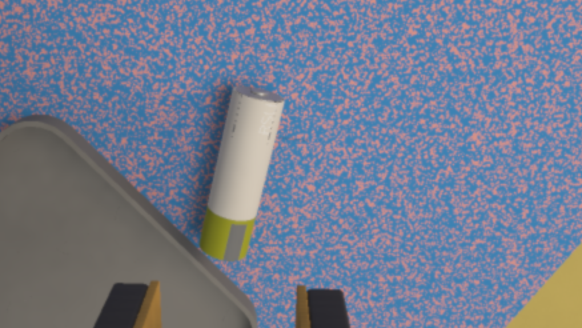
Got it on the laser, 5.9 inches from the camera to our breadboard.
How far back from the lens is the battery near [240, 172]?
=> 8.9 inches
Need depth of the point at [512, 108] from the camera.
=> 9.8 inches
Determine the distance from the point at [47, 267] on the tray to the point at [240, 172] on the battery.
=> 4 inches
